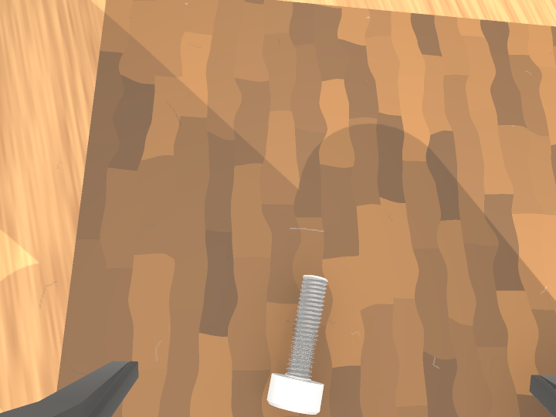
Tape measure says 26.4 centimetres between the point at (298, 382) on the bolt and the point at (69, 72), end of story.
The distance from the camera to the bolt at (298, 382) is 24.6 centimetres.
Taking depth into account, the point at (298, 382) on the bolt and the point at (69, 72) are 26.4 centimetres apart.
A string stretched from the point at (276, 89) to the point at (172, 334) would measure 19.1 centimetres.
